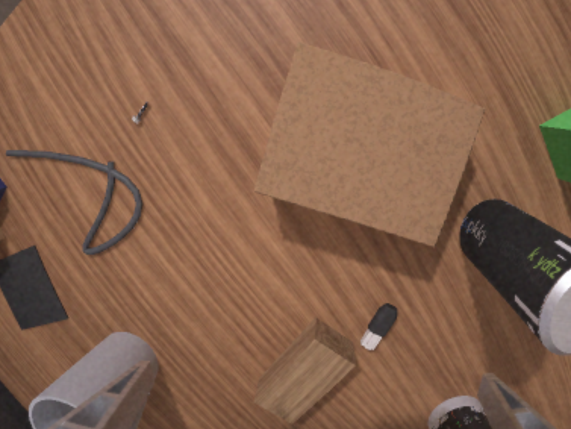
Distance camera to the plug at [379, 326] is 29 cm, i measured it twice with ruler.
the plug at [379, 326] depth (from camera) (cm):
29
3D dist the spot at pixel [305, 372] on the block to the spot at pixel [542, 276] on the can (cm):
19
